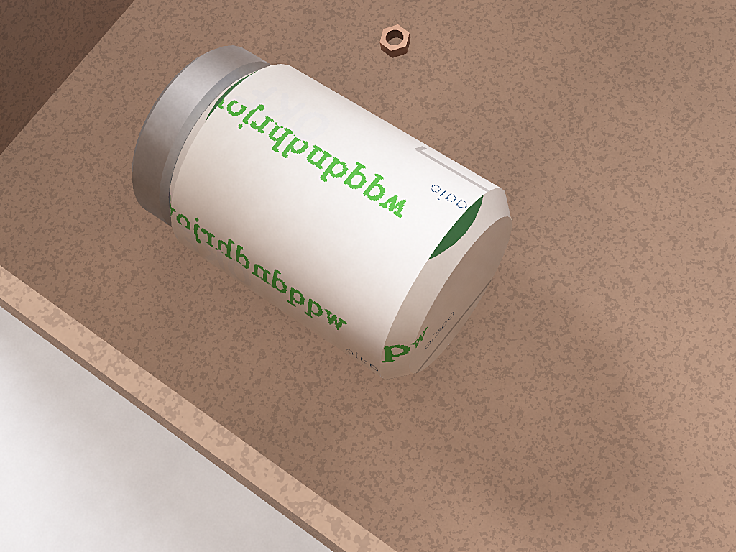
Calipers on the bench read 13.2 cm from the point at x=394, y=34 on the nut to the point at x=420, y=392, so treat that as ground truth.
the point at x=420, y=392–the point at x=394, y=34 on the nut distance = 13.2 cm
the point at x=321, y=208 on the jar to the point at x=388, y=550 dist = 14.8 cm
